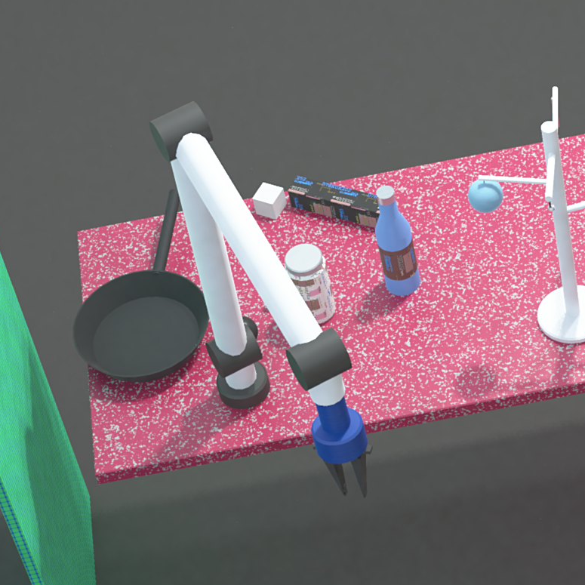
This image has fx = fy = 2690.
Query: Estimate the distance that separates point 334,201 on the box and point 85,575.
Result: Looks like 0.96 m.
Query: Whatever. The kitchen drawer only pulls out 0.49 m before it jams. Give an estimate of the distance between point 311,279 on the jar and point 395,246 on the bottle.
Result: About 0.15 m, straight-line.
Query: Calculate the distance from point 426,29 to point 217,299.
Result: Straight line: 2.01 m.
